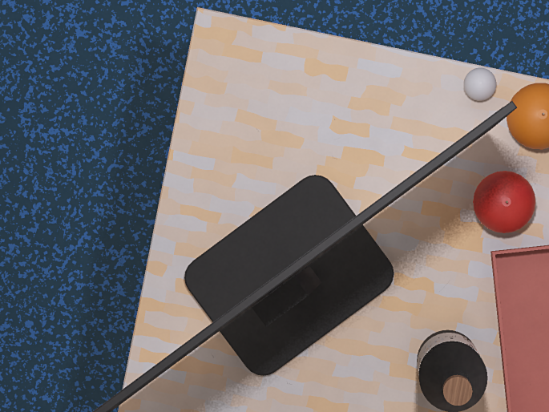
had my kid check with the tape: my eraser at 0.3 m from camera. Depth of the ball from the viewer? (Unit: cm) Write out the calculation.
Physical size ~ 3.8 cm
Edges: (463, 84), (495, 84)
Size in pixels = 495 - 463 = 32 px
Focal length ~ 1450 px
Depth = focal length * physical size / size in pixels = 1450 * 3.8 / 32 = 172.2 cm
